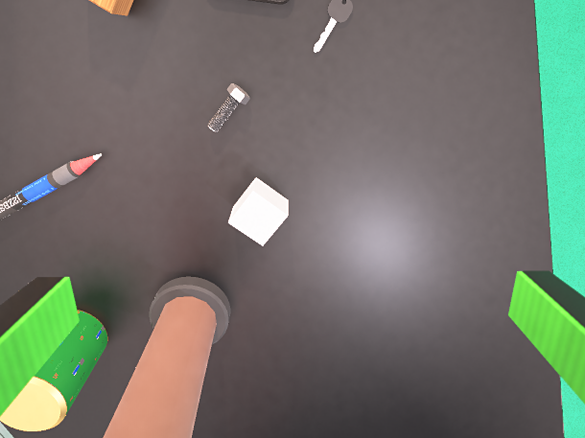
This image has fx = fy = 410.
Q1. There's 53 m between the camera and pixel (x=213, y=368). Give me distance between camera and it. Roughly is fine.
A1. About 53cm, going by the photo. Is 53 m a typo?

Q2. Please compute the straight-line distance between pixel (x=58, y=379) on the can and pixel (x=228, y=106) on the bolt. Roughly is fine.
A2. 31cm

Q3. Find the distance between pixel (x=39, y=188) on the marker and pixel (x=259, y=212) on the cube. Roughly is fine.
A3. 22cm

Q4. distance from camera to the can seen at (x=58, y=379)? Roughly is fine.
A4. 40cm

